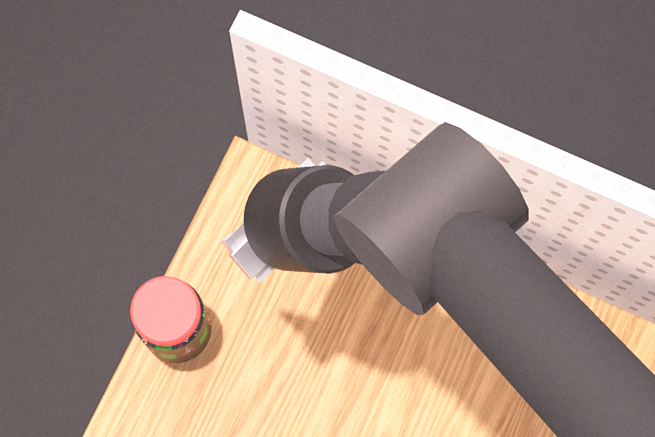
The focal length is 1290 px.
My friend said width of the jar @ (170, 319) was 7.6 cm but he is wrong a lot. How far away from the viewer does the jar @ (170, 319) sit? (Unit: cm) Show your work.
True span ≈ 5.8 cm
Edge pixels: (138, 336), (202, 303)
Apparent span = √((202 − 138)² + (336 − 303)²) = 72 px
Depth = focal length × true span ÷ apparent span = 1290 × 5.8 ÷ 72 = 103.9 cm
